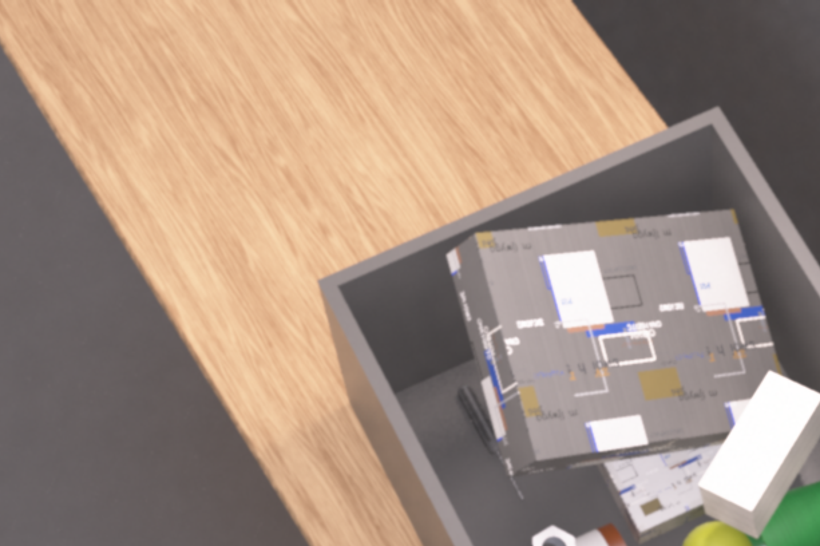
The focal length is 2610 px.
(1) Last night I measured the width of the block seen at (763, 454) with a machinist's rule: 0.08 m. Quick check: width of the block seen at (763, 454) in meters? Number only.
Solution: 0.08
